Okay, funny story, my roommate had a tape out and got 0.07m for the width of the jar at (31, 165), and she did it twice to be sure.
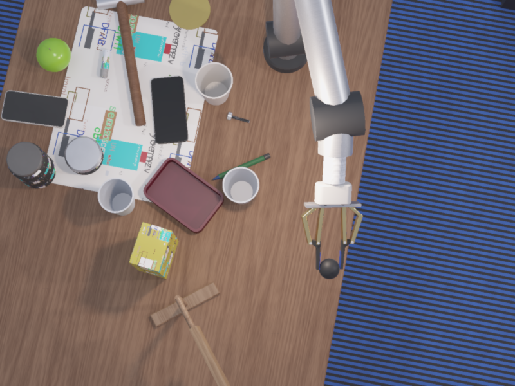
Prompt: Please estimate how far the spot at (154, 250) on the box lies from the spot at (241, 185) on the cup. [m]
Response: 0.26m.

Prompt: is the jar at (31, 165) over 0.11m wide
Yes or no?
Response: No.

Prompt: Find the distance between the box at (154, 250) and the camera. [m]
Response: 1.78m.

